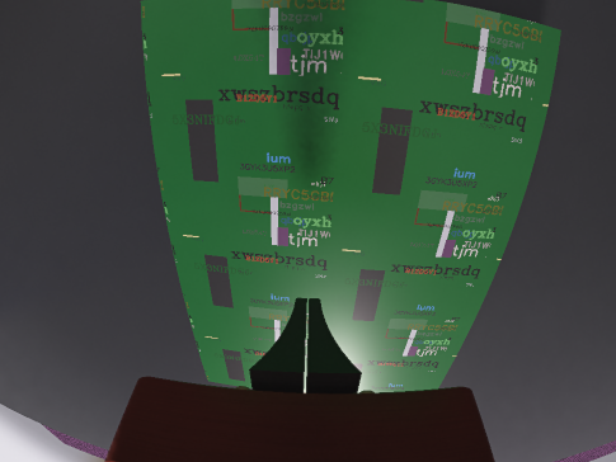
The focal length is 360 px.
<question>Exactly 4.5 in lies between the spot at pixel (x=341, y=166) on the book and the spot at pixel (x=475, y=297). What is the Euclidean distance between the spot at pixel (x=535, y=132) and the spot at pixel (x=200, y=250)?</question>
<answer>Straight line: 7.1 in.</answer>
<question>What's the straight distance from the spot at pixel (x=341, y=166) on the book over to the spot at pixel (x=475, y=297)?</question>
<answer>The stated value is 4.5 in.</answer>
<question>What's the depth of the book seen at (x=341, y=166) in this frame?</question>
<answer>It's 6.1 in away.</answer>
